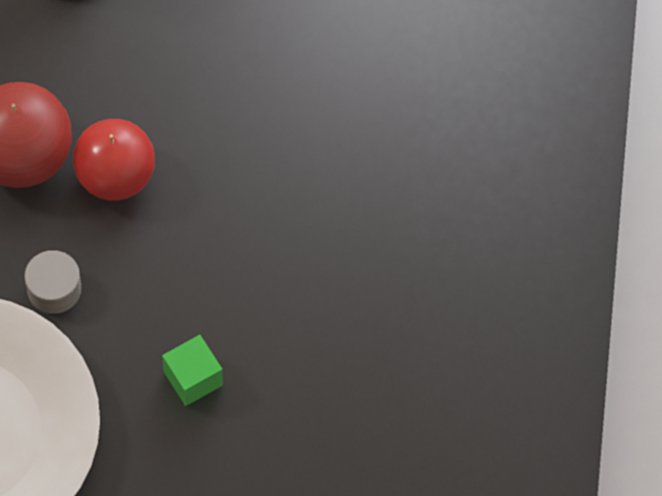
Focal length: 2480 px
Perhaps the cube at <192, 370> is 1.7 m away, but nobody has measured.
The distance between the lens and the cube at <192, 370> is 1.79 m.
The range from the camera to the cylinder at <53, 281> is 1.82 m.
